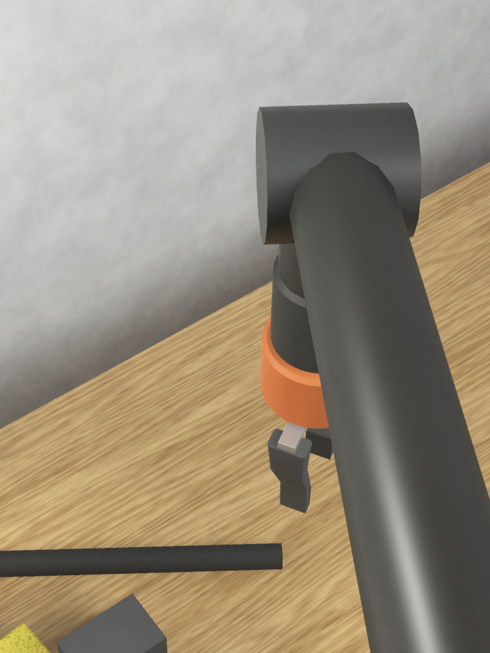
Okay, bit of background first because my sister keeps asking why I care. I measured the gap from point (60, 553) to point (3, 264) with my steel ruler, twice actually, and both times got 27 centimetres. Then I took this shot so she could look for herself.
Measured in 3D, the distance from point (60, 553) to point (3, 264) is 27 centimetres.
